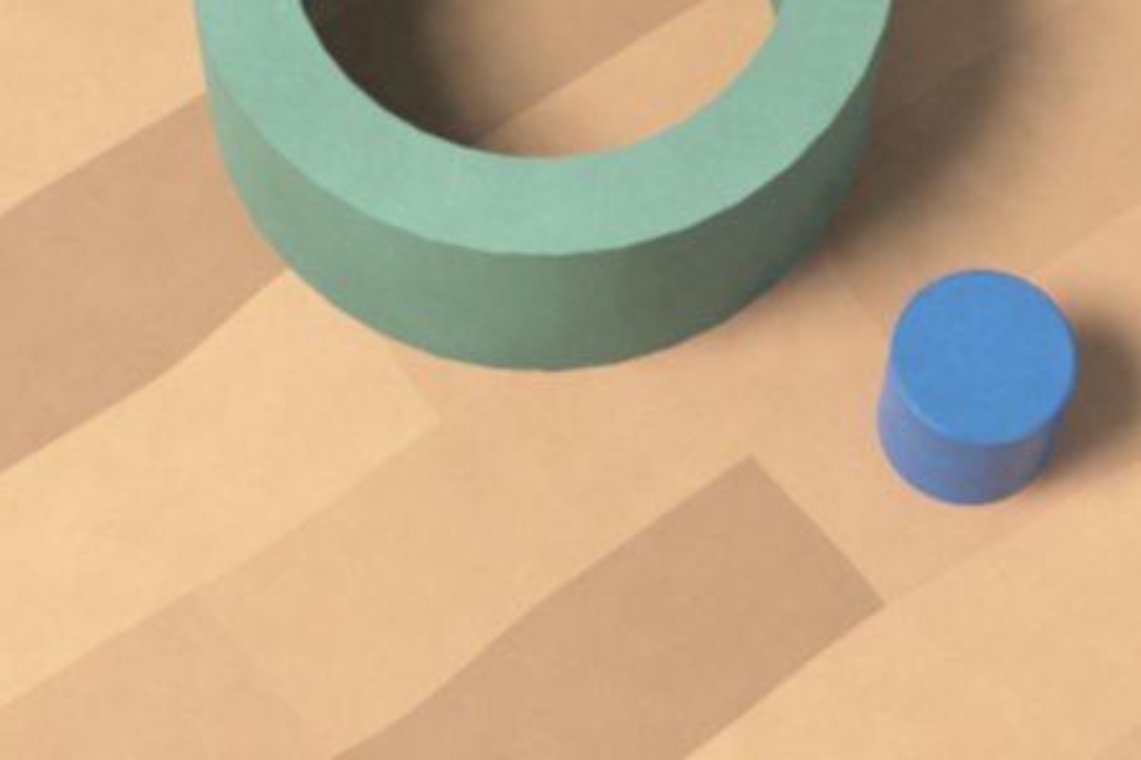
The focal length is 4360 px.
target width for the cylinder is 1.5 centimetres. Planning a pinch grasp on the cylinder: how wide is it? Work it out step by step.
Depth ≈ 63.9 cm
Opposite edges: (885, 368), (1066, 407)
Size in the image = √((1066 − 885)² + (407 − 368)²) = 185 px
Actual size = depth × size in the image / focal length = 63.9 × 185 / 4360 = 2.7 cm
